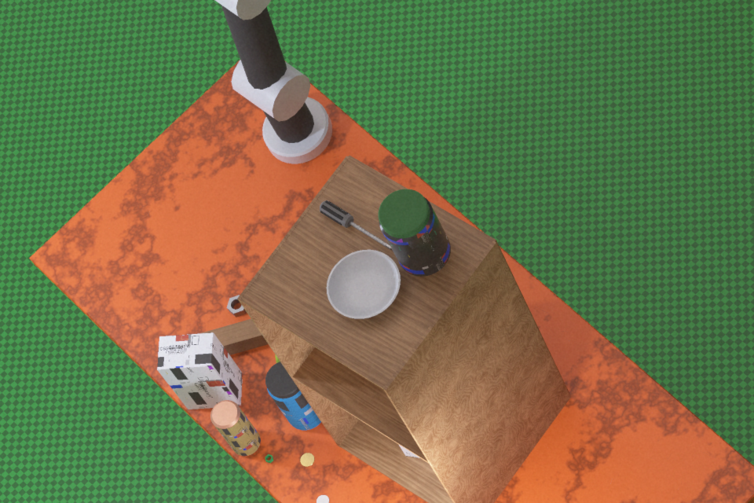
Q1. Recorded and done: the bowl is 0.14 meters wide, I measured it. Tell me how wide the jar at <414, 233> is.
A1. 0.1 meters

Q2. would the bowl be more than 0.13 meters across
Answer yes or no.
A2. yes

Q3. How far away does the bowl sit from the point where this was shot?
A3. 5.62 meters

